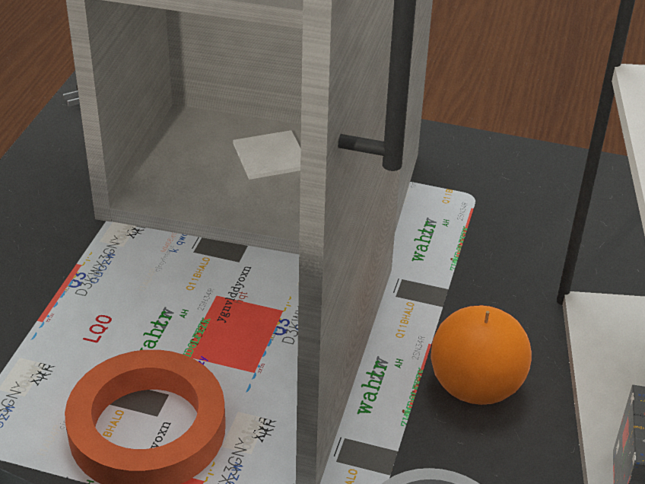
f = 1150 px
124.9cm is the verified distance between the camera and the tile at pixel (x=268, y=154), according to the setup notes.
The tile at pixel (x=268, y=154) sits 124.9cm from the camera.
